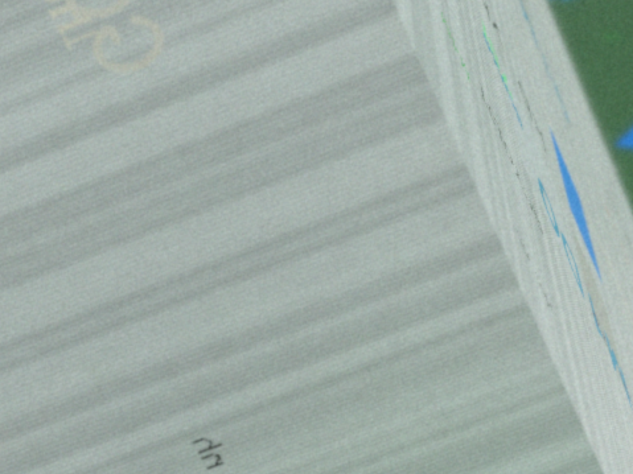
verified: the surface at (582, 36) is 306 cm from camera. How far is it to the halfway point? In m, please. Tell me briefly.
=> That would be 1.53 metres.
